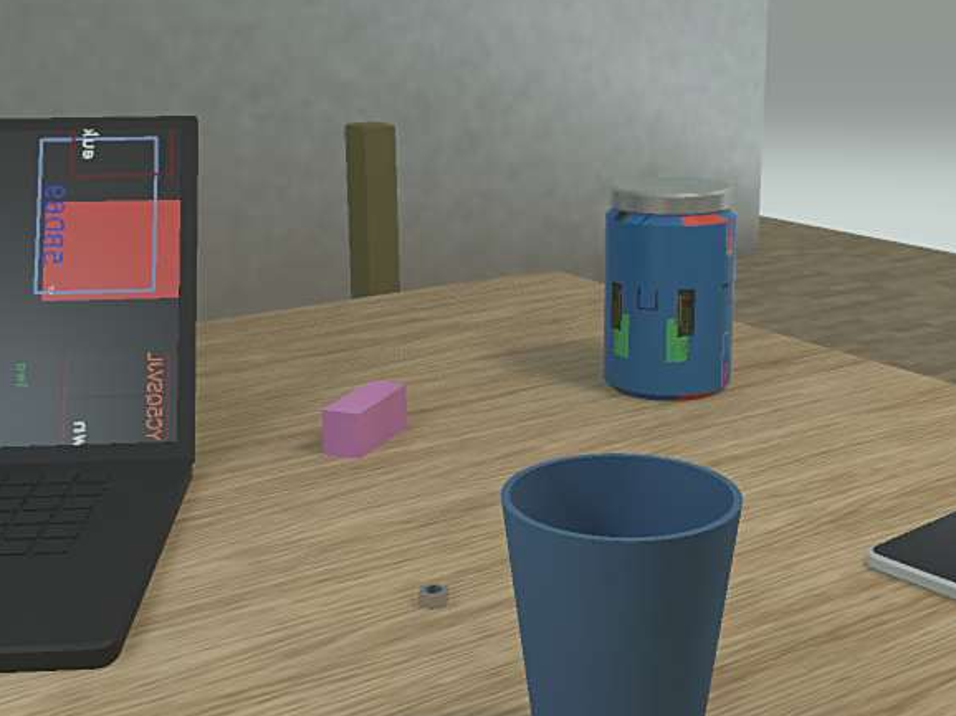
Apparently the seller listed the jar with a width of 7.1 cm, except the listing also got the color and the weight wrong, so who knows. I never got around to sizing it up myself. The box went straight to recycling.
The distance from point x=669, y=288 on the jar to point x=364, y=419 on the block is 22.1 cm.
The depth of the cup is 45.3 cm.
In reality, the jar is 8.5 cm wide.
